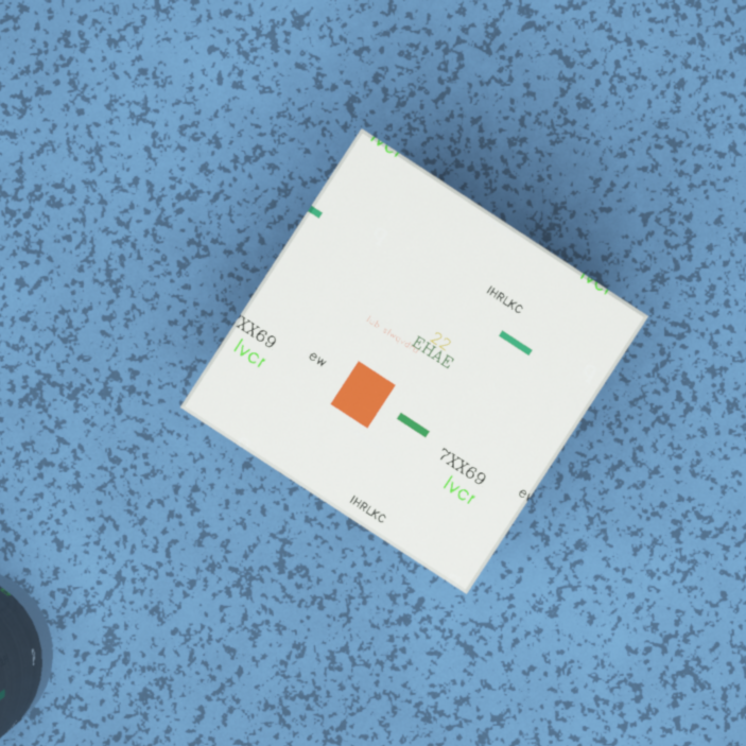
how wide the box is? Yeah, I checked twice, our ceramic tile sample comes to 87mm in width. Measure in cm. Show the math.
Depth ≈ 42.9 cm
Edges: (270, 267), (558, 455)
Span in the image = √((558 − 270)² + (455 − 267)²) = 344 px
Focal length ≈ 2020 px
Real span = depth × span in the image / focal length = 42.9 × 344 / 2020 = 7.3 cm
